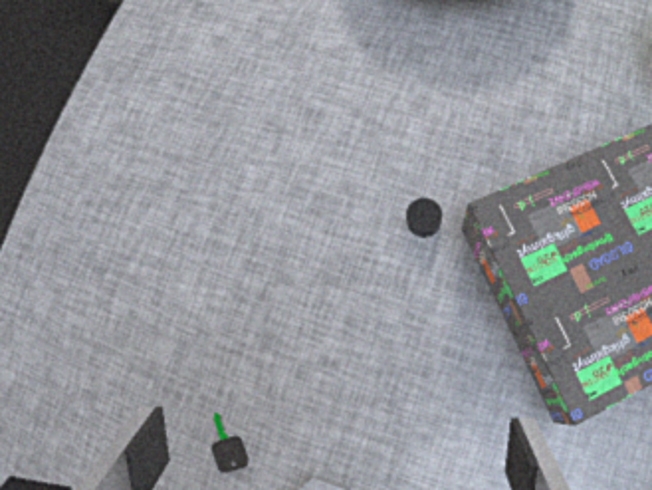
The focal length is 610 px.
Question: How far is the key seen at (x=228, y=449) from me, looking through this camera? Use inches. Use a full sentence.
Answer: The key seen at (x=228, y=449) has a depth from the camera of 15.5 in.

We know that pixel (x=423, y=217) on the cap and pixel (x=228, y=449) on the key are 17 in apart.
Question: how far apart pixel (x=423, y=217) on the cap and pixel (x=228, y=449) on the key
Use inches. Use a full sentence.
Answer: The segment joining pixel (x=423, y=217) on the cap and pixel (x=228, y=449) on the key has a length of 17 in.

